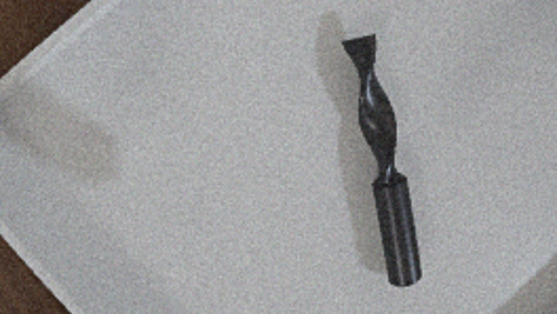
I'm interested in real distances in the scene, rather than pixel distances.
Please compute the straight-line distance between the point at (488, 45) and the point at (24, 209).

172mm

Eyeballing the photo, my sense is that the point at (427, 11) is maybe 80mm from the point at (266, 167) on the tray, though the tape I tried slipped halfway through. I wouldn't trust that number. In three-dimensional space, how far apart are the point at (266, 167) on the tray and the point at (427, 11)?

77mm

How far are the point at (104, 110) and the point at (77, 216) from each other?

37mm

